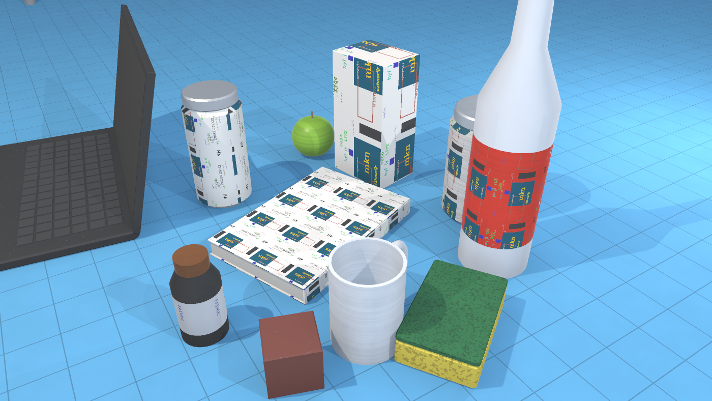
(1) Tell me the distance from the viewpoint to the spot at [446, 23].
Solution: Its depth is about 1.426 m.
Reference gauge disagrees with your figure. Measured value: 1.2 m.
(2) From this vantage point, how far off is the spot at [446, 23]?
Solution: 1.2 m.
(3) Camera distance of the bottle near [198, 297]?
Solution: The camera is 0.395 m from the bottle near [198, 297].
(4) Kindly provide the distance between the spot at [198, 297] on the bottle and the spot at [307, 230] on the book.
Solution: I get 0.148 m.
